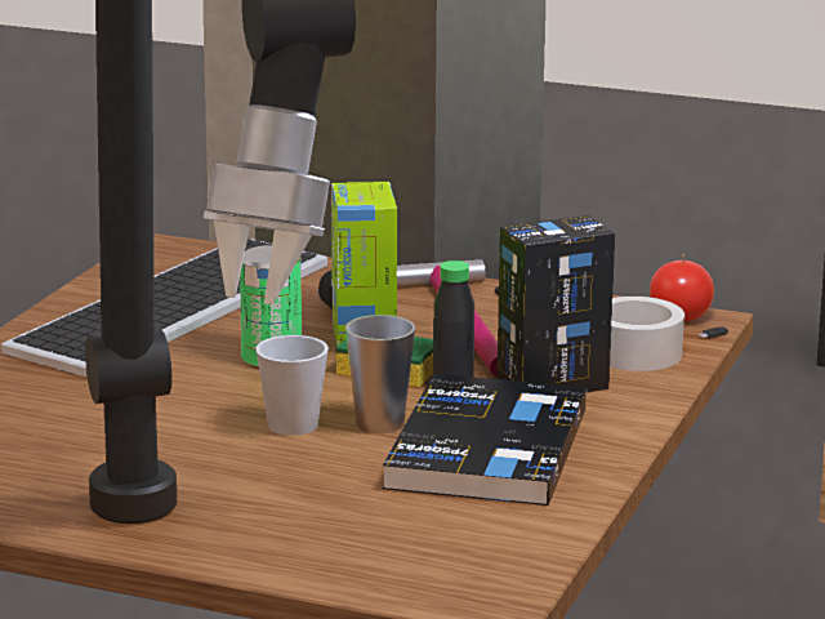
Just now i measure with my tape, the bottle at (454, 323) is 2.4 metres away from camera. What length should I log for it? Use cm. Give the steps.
Distance from the camera = 240.0 cm (as stated)
Opposite edges: (453, 261), (453, 374)
Apparent size = 374 - 261 = 113 px
Focal length ≈ 2330 px
Real size = distance from the camera · apparent size / focal length = 240.0 · 113 / 2330 = 11.6 cm
